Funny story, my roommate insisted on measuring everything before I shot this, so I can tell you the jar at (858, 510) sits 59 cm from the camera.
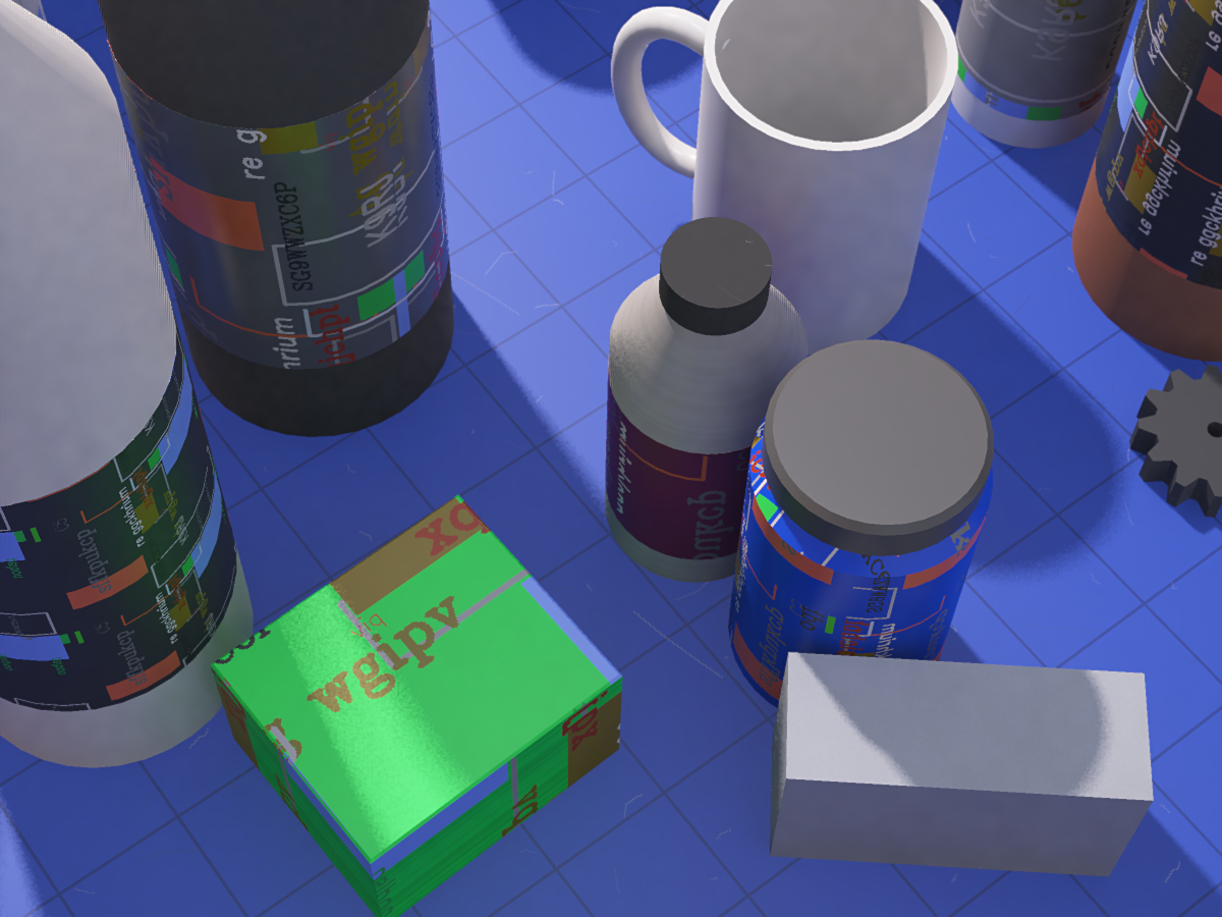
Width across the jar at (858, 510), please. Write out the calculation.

Distance ≈ 59.0 cm (from the question)
Edges: (742, 512), (976, 543)
Size in pixels = √((976 - 742)² + (543 - 512)²) = 236 px
Focal length ≈ 2220 px
Real size = distance · size in pixels / focal length = 59.0 · 236 / 2220 = 6.3 cm
